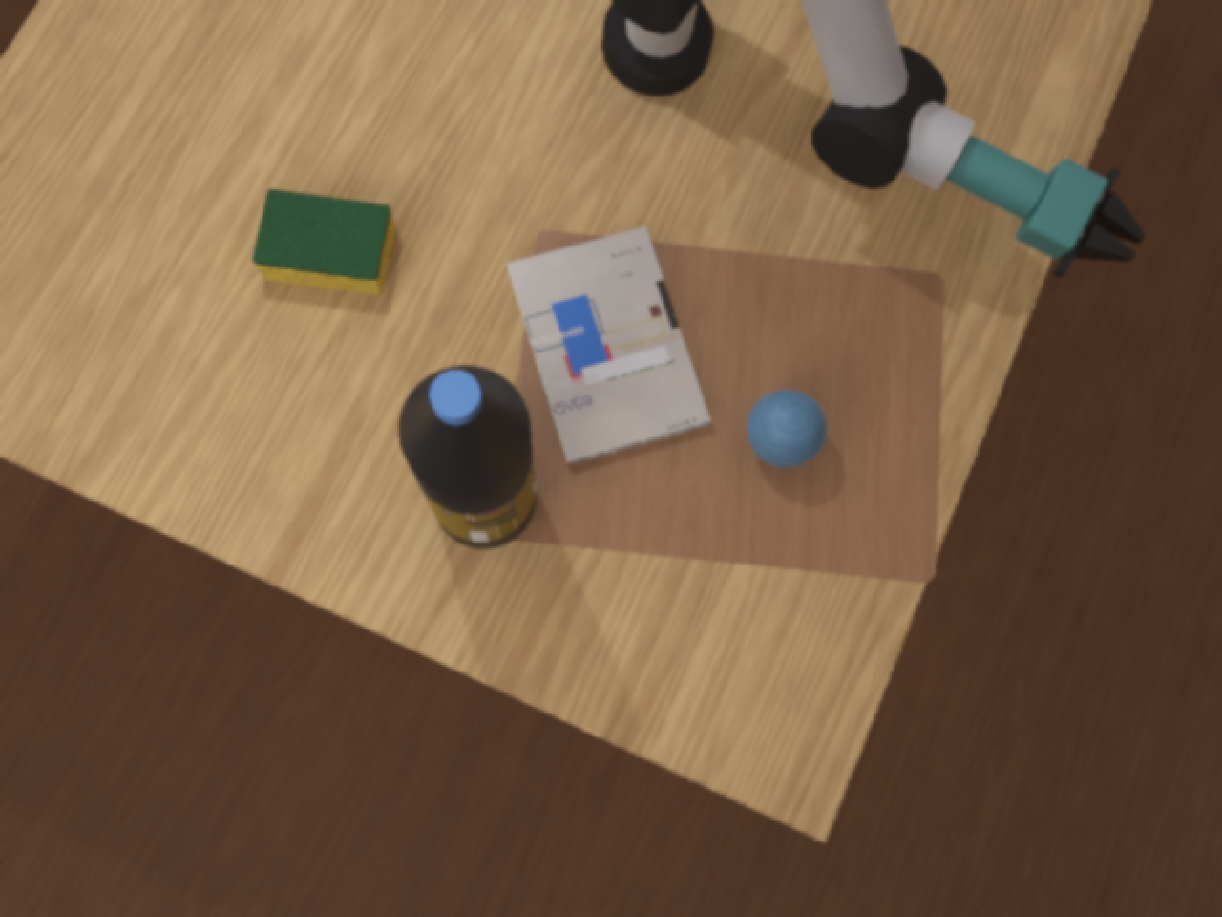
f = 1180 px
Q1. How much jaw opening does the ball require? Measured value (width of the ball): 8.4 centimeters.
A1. 8.4 centimeters

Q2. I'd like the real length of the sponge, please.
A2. Approximately 14.9 centimeters

